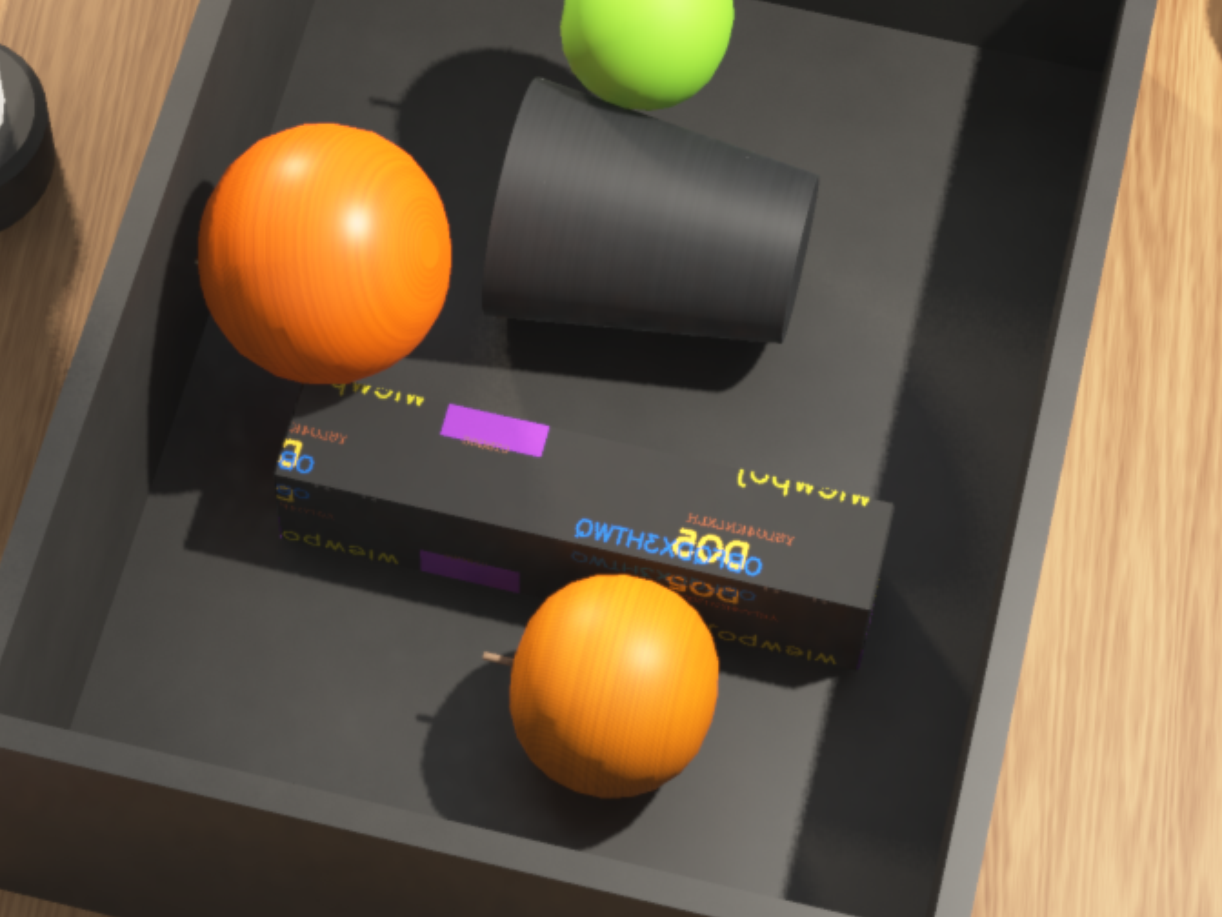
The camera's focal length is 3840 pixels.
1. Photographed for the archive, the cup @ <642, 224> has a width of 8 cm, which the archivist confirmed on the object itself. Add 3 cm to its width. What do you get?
11 cm.
